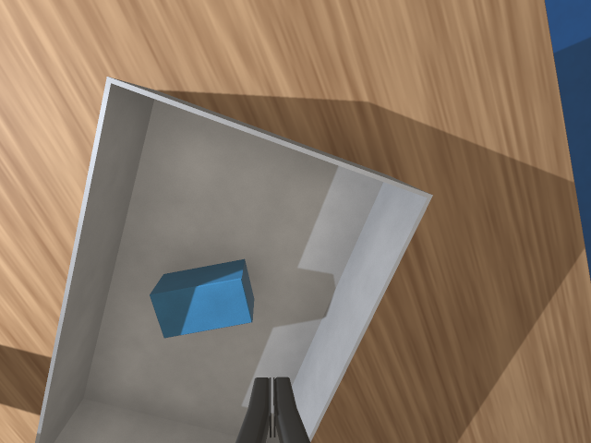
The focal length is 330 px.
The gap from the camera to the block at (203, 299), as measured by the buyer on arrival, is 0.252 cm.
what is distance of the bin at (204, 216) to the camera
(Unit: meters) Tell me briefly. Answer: That's 0.272 m.
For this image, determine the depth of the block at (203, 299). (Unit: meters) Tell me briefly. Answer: 0.252 cm can't be right. It looks like about 0.252 m.
